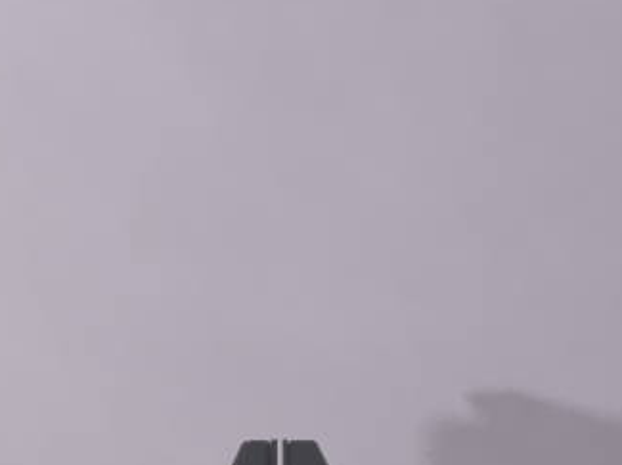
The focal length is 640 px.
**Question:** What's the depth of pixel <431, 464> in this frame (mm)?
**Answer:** 238

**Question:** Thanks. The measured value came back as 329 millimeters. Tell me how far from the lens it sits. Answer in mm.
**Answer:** 329

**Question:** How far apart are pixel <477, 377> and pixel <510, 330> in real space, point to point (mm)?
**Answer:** 29

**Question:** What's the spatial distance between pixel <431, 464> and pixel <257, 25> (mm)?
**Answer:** 229

